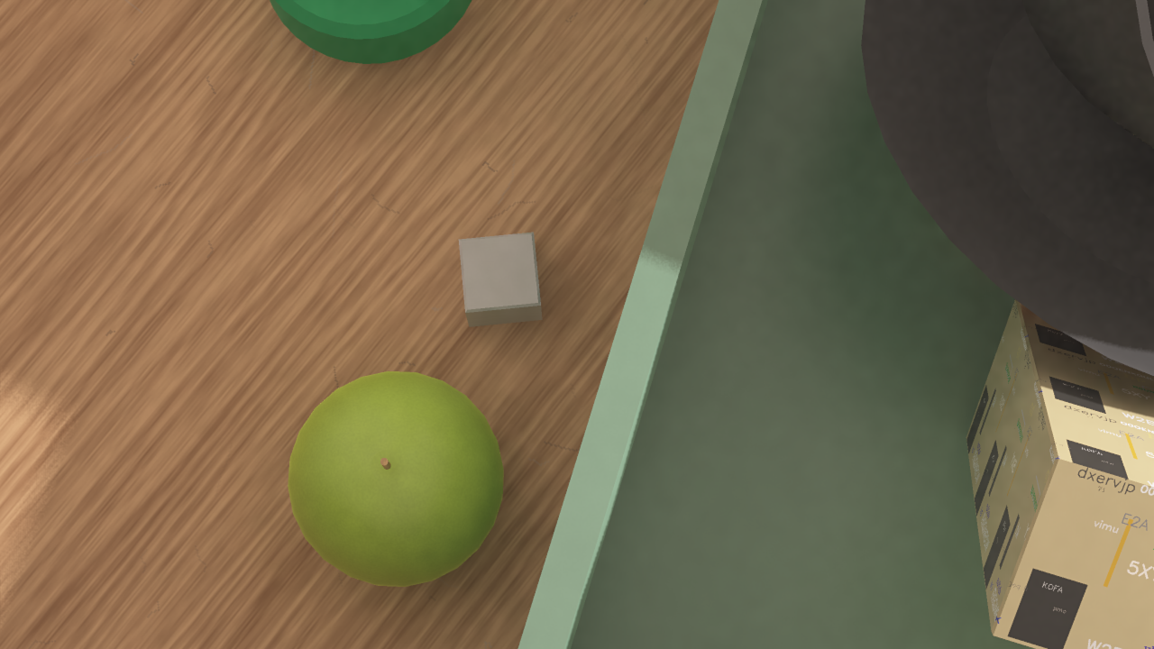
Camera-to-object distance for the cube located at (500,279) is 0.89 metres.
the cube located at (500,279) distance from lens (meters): 0.89
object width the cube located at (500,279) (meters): 0.034
